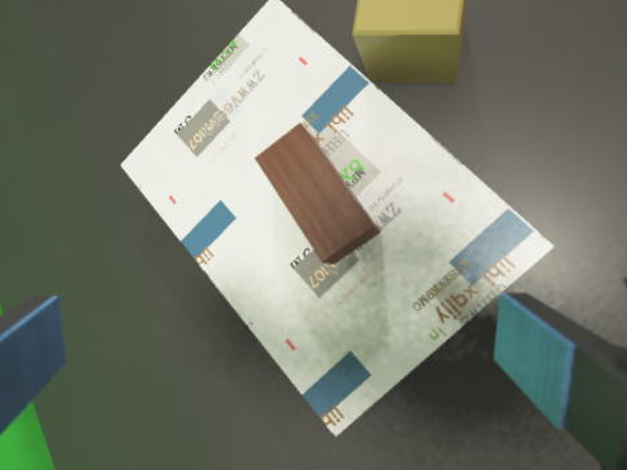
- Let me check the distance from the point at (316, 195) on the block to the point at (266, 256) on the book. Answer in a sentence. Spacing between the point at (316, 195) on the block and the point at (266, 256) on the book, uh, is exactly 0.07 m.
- I get 0.07 m.
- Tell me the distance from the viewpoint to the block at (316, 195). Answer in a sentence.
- The depth is 0.3 m.
